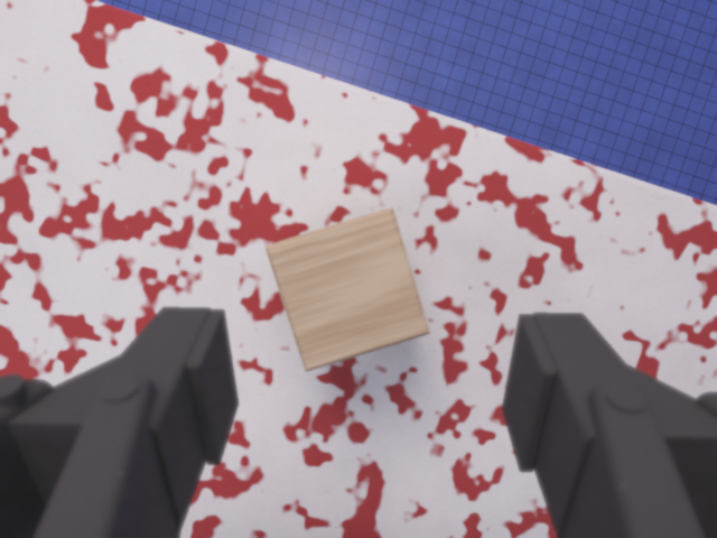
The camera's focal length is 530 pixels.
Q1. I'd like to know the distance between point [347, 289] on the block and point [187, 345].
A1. 60 millimetres

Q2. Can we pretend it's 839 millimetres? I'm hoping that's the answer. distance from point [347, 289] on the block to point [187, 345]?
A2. 60 millimetres

